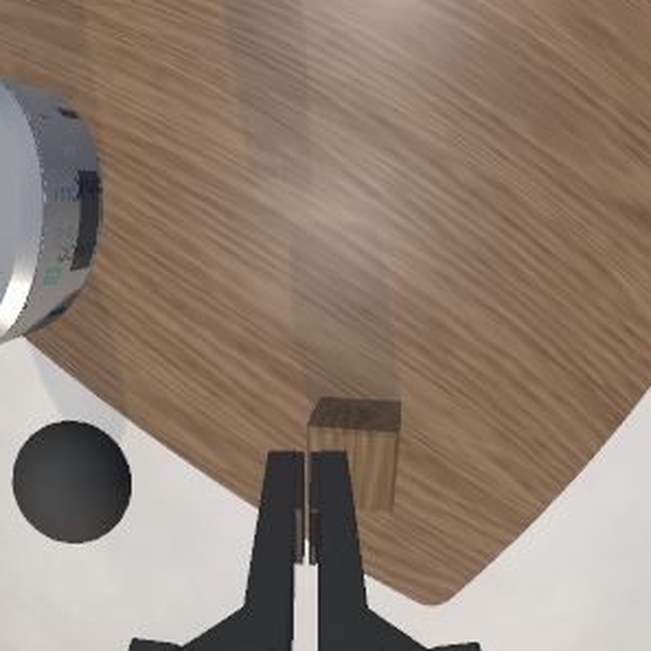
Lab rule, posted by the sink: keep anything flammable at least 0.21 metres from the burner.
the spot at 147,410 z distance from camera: 0.144 metres
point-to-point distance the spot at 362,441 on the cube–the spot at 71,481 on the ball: 0.081 metres
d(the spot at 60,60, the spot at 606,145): 0.163 metres
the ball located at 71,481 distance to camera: 0.116 metres
